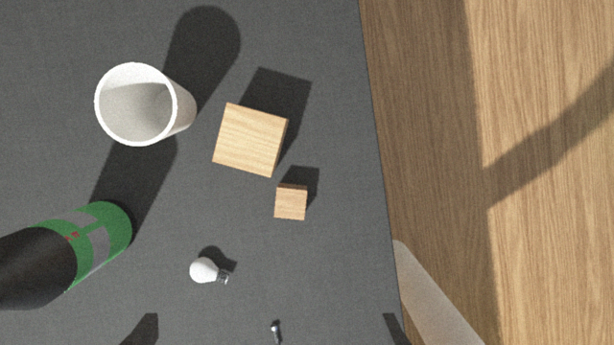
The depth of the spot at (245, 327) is 47.9 cm.
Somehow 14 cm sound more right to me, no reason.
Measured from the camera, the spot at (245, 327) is 47.9 cm away.
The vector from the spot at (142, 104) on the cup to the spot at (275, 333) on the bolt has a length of 30.2 cm.
